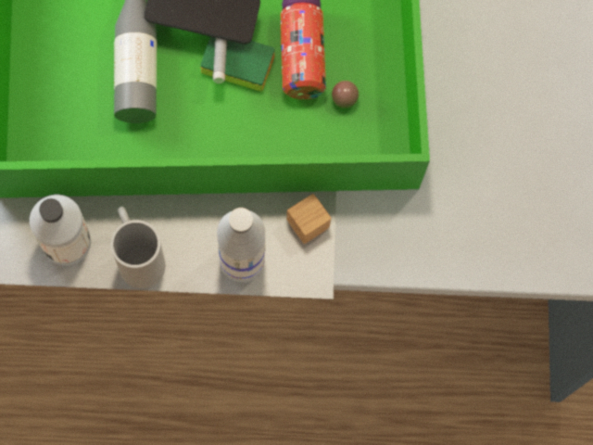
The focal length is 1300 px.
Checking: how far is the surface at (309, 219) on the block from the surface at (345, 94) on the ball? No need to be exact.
Approx. 20 centimetres
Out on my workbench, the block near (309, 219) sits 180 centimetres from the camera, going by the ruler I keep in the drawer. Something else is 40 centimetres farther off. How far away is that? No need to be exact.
220 centimetres
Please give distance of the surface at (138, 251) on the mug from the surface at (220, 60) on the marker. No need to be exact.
Approx. 30 centimetres
